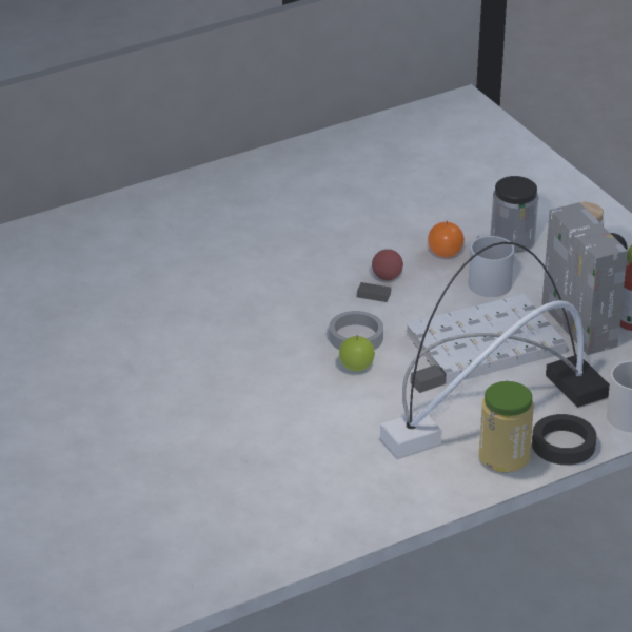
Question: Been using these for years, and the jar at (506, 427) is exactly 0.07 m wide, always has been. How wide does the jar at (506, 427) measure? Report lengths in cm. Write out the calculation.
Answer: Real size = 7.0 cm (as stated)
There's nothing to calculate: the width is 7.0 cm.
